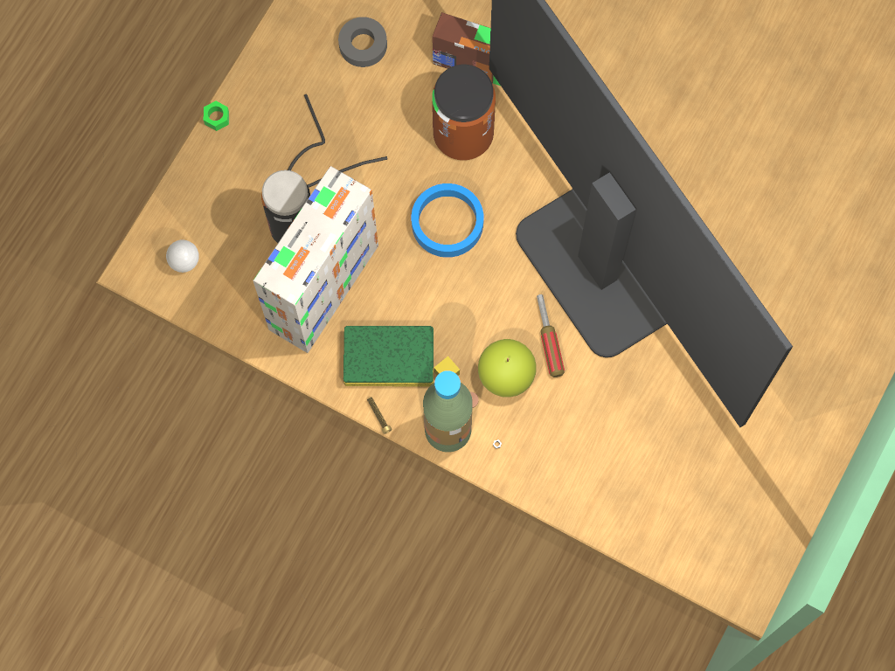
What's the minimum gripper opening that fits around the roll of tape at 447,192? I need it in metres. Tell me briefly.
roughly 0.09 m
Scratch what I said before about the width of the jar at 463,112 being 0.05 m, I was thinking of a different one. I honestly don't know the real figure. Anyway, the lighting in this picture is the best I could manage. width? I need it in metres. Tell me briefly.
Looks like 0.08 m.
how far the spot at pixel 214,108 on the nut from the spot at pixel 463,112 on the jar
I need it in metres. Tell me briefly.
0.36 m or so.
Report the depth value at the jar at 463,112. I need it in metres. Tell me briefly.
It's about 2.46 m away.
